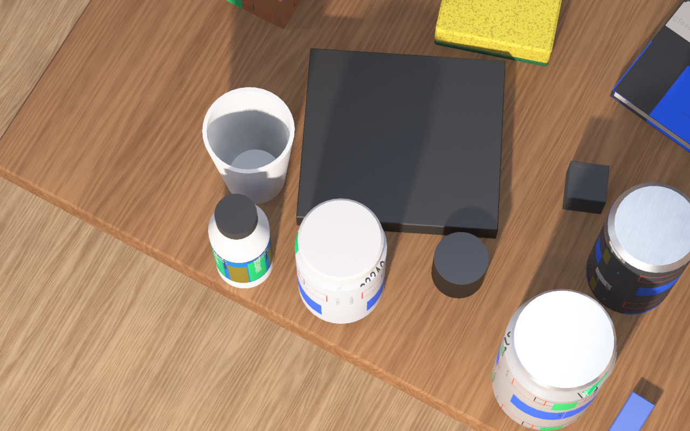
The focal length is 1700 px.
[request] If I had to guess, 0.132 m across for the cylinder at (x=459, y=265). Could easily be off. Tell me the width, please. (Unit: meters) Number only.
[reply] 0.04
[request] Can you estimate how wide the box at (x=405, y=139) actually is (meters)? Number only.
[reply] 0.153
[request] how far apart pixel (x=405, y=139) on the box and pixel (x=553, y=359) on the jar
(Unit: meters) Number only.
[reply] 0.245
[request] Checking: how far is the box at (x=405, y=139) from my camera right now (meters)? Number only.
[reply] 1.31
